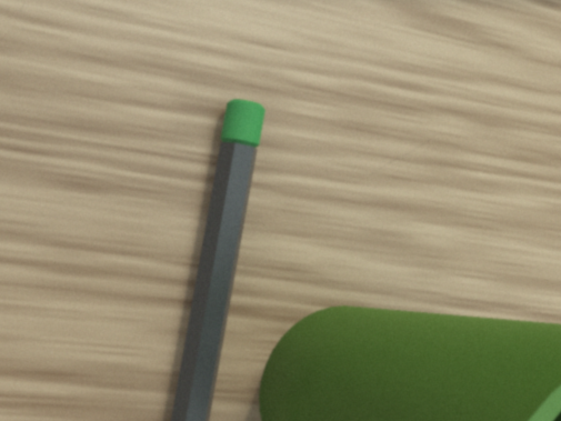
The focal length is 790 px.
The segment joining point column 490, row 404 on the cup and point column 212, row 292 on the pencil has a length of 9 cm.
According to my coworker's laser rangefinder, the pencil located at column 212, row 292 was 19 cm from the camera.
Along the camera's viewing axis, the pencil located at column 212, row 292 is 19 cm out.
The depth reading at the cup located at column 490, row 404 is 12 cm.
